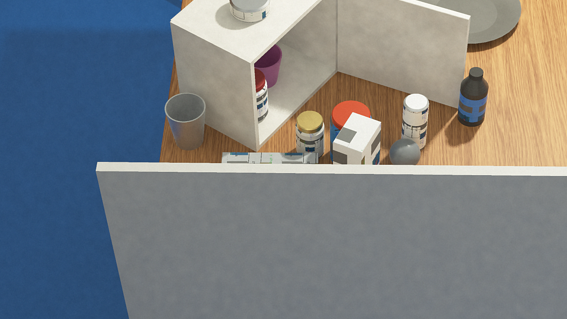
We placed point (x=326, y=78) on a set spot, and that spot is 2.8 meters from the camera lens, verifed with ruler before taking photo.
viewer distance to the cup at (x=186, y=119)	2.7 meters
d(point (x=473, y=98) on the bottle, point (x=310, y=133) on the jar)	0.36 meters
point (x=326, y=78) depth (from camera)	2.8 meters
